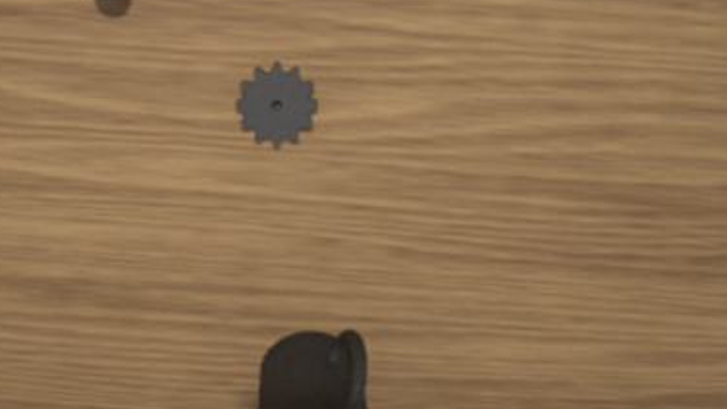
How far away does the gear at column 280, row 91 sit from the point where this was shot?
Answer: Close to 16.2 in.
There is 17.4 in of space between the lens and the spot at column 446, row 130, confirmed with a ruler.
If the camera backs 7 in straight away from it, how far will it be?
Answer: That would be 24.4 in.
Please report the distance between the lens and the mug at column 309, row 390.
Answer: It's 16.9 in away.
